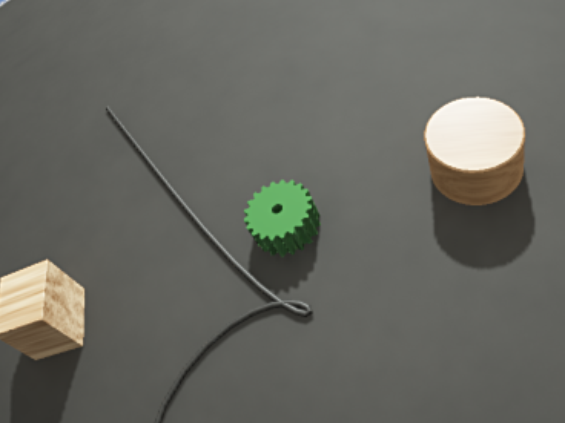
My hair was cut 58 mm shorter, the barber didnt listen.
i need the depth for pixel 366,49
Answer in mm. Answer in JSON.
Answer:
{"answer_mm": 403}
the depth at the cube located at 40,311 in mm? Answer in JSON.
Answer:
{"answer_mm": 308}
